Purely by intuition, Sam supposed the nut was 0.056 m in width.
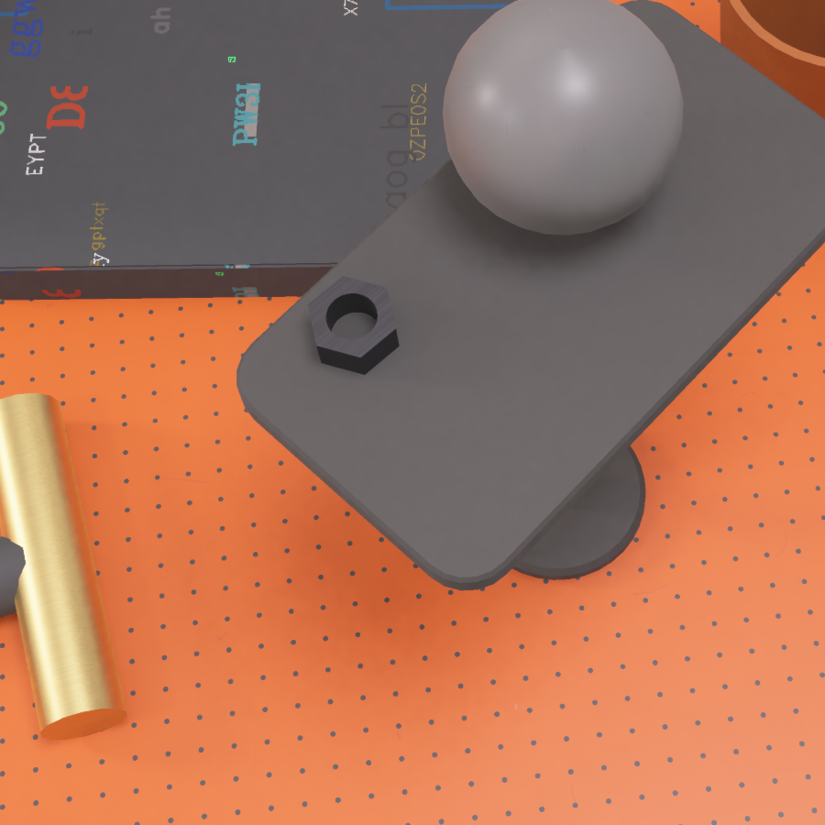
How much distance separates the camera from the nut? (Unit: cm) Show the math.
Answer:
True span: about 1.9 cm
Edge pixels: (313, 333), (392, 317)
Span in pixels = sqrt((392 - 313)^2 + (333 - 317)^2) = 81 px
Focal length: about 1710 px
Depth = focal length * true span / span in pixels = 1710 * 1.9 / 81 = 40.1 cm
